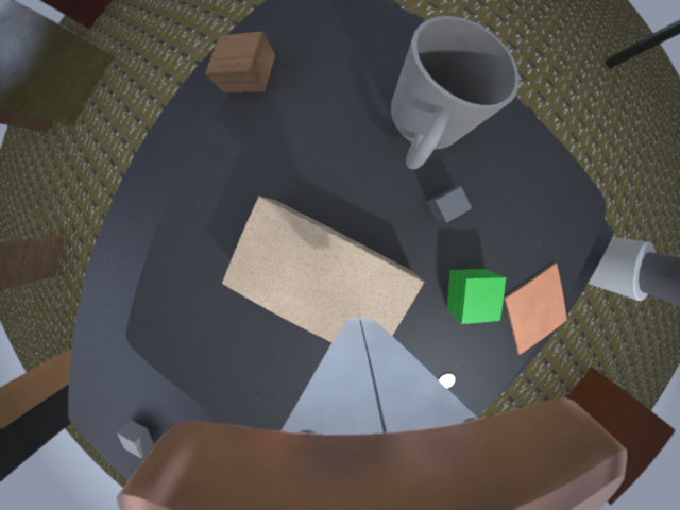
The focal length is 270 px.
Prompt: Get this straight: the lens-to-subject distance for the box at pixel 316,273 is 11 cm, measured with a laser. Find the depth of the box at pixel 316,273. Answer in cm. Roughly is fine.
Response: 11 cm

